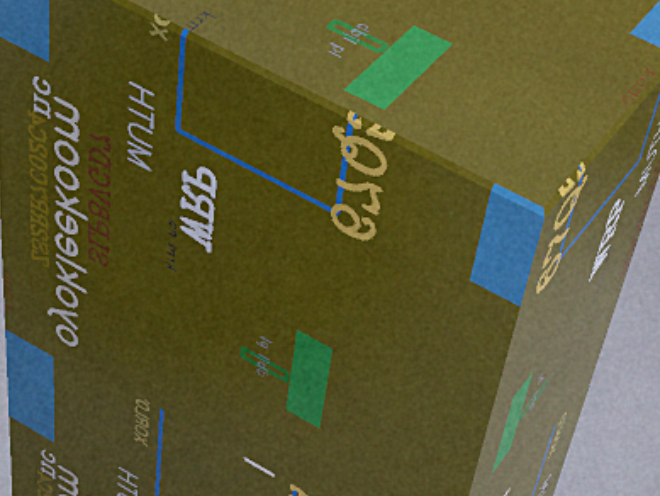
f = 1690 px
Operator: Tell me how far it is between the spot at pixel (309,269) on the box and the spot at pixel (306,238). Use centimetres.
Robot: Approx. 0.6 cm.
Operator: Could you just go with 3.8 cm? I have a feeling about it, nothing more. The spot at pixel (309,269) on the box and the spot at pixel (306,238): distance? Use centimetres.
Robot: Approx. 0.6 cm.
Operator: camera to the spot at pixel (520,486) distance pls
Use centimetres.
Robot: Approx. 30.9 cm.
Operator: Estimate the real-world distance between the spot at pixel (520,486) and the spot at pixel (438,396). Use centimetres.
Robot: Approx. 5.6 cm.
